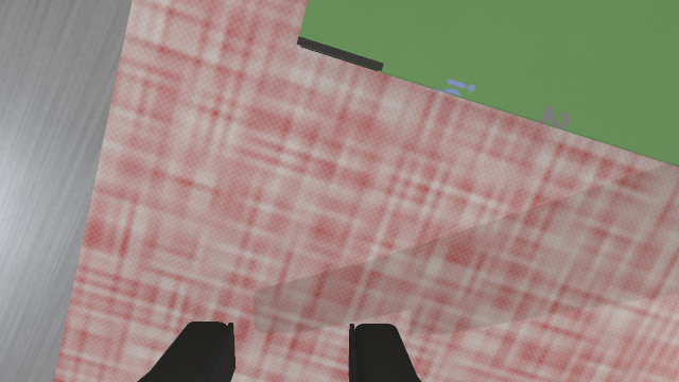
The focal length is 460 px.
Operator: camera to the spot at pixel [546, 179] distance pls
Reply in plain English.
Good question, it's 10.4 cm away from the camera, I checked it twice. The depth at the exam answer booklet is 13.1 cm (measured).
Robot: 10.4 cm from the camera.
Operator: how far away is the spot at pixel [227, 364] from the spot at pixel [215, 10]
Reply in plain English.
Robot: It comes to 7.4 cm.
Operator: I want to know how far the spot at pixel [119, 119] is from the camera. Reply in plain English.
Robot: It's 10 cm away.
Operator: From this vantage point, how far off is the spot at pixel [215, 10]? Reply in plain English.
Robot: It's 9.5 cm away.
